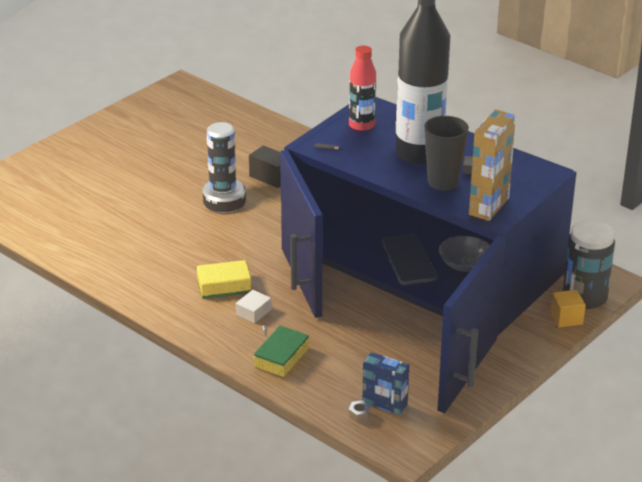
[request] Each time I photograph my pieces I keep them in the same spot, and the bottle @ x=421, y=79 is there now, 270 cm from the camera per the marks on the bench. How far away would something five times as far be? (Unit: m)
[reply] 13.5 meters.
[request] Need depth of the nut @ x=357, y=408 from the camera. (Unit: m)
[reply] Around 2.58 meters.
